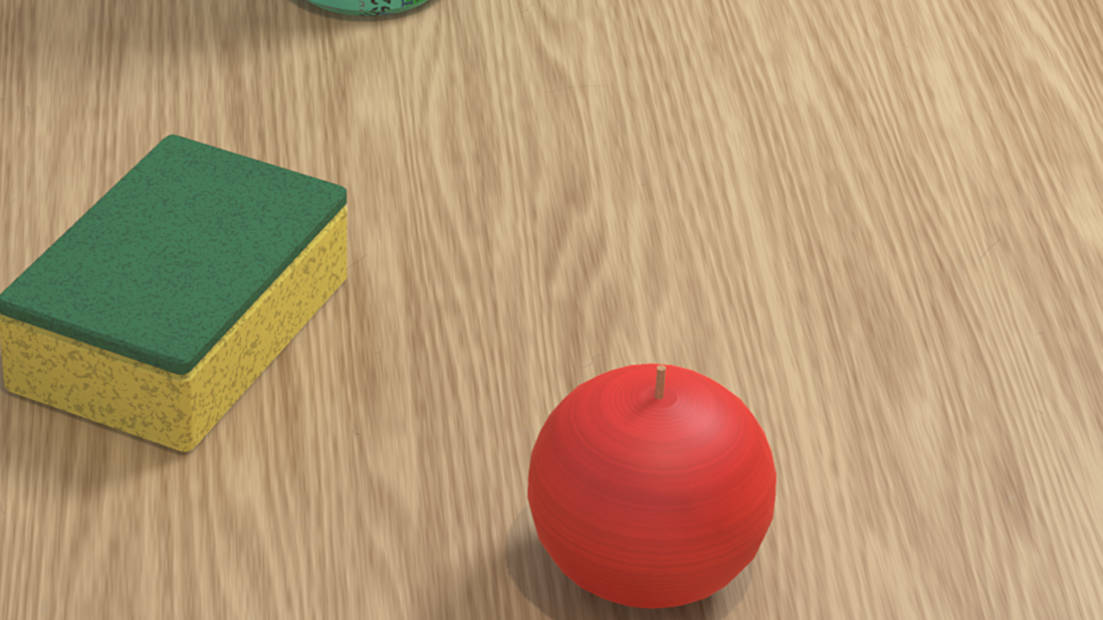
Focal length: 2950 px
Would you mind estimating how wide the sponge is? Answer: 76 millimetres
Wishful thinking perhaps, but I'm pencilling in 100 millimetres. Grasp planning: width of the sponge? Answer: 76 millimetres
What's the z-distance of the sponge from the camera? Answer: 901 millimetres
